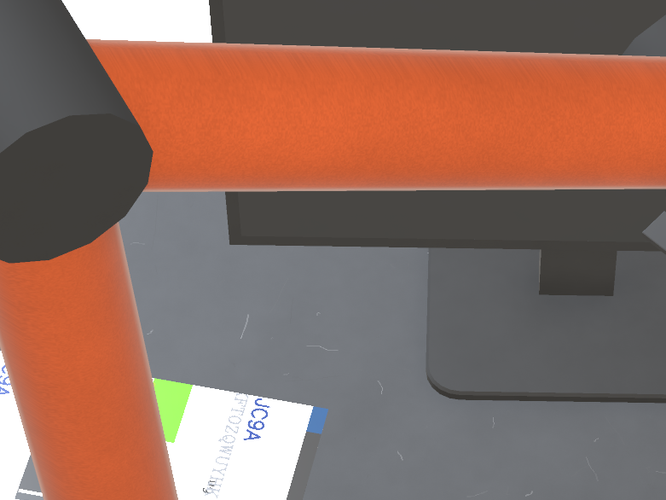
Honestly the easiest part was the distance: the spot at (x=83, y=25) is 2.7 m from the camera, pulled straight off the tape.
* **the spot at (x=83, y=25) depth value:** 2.7 m.
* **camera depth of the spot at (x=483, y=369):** 1.76 m.
